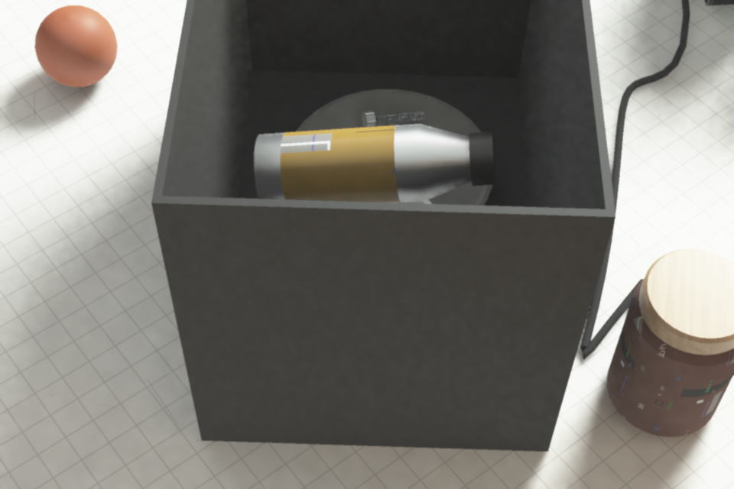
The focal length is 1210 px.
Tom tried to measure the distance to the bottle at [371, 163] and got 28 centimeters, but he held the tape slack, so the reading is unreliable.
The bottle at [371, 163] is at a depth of 67 centimeters.
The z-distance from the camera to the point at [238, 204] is 52 centimeters.
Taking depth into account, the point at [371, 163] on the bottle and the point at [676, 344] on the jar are 19 centimeters apart.
